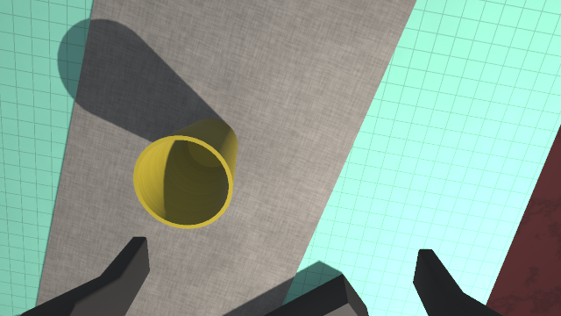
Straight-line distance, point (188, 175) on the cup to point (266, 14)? My estimate is 15.2 cm.
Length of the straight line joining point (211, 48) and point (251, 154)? approx 10 cm
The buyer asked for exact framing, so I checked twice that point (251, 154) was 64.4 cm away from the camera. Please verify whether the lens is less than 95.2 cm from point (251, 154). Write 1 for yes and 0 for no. 1
